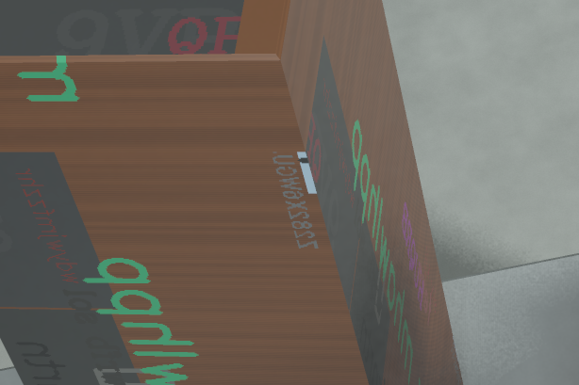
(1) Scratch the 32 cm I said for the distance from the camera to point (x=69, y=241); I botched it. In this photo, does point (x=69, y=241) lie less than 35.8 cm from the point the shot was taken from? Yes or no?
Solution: no
